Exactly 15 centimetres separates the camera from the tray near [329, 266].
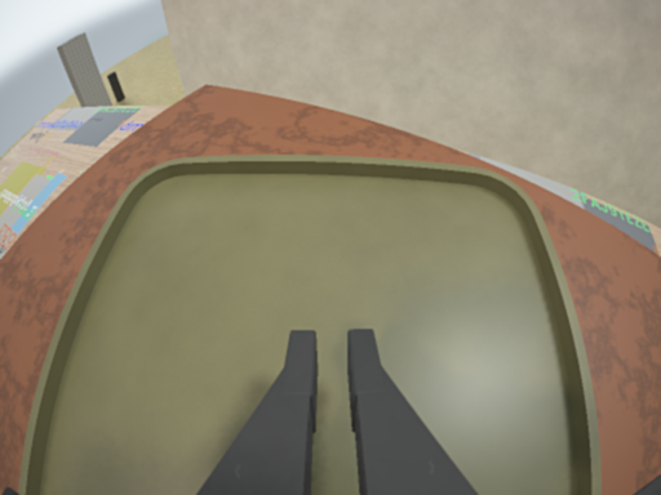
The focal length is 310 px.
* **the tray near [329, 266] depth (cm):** 15
